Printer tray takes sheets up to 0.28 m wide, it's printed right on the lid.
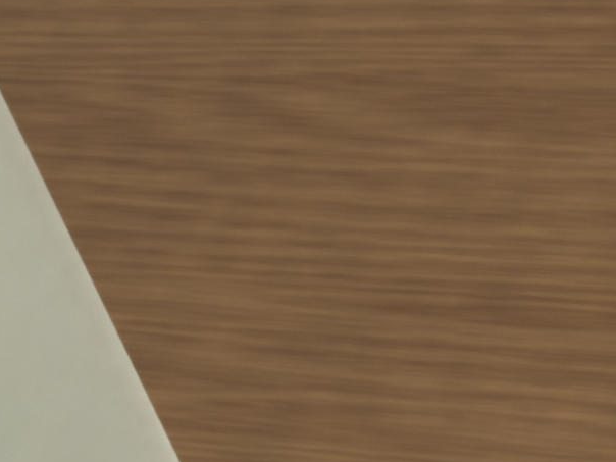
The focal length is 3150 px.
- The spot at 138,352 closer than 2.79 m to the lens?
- yes
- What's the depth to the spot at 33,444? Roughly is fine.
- 0.35 m
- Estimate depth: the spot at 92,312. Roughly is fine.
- 0.37 m
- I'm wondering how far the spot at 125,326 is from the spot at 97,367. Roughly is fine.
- 1.91 m
